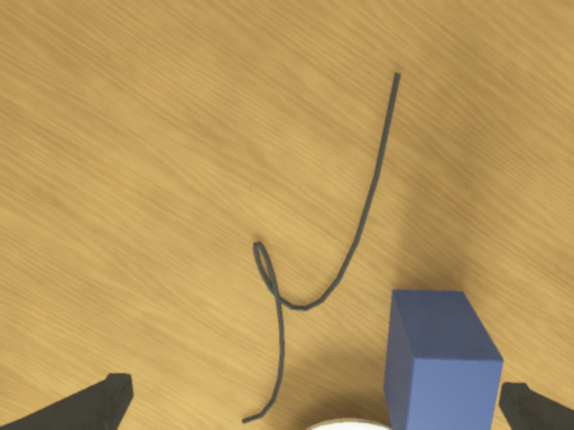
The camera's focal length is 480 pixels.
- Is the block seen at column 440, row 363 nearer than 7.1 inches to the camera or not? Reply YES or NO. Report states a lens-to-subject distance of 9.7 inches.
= NO
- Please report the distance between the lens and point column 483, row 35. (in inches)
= 10.1
